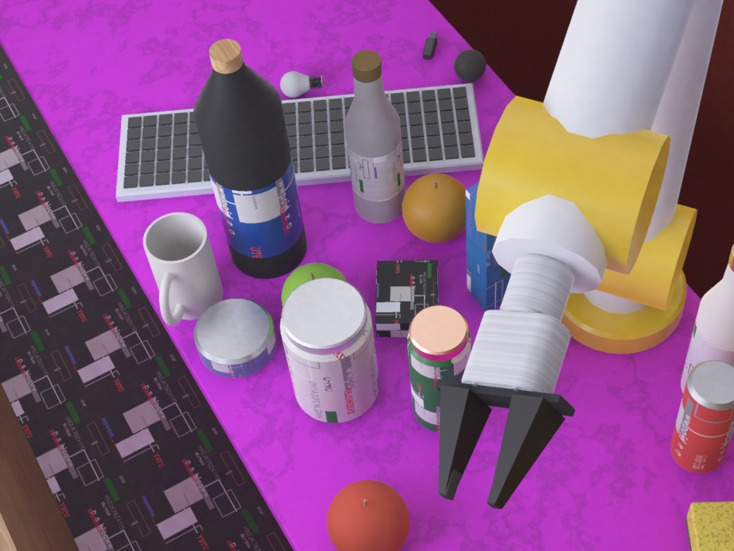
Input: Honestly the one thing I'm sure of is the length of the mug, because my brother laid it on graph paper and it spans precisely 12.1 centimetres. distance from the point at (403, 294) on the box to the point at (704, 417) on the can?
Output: 35.6 centimetres
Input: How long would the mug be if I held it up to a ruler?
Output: 12.1 centimetres
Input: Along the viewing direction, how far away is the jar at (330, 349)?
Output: 120.3 centimetres
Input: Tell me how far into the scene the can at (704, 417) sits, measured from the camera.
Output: 116.4 centimetres
